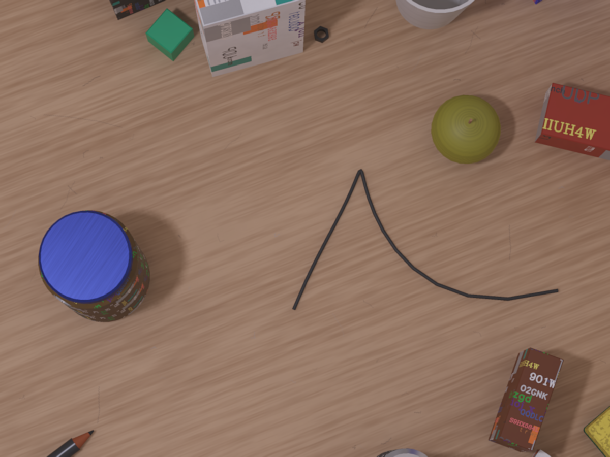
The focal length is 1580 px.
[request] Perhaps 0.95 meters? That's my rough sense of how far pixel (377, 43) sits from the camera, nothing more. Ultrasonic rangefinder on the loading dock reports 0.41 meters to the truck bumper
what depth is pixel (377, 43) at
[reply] 1.45 meters
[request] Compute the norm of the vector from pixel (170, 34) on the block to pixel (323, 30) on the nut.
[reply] 0.14 meters
